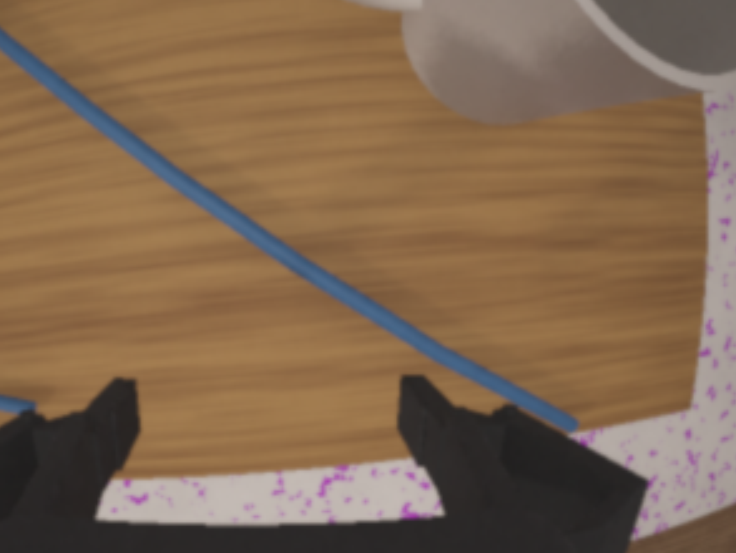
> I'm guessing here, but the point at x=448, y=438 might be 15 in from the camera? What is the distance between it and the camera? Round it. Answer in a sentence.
Seen from the camera, the point at x=448, y=438 lies at a depth of 5 in.
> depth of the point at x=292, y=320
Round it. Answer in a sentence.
The point at x=292, y=320 has a depth from the camera of 8 in.
